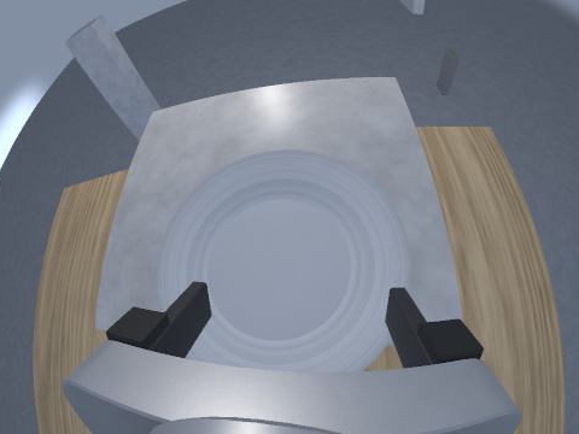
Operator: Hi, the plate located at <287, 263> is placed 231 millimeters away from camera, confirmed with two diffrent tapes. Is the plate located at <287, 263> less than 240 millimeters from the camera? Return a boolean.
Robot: True
